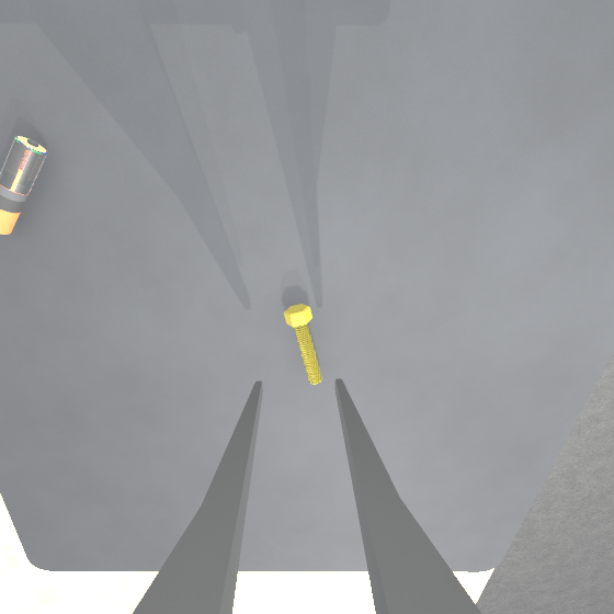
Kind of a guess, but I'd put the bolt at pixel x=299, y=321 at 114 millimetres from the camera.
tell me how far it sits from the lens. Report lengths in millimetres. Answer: 155 millimetres
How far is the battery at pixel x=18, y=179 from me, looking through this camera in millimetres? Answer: 128 millimetres
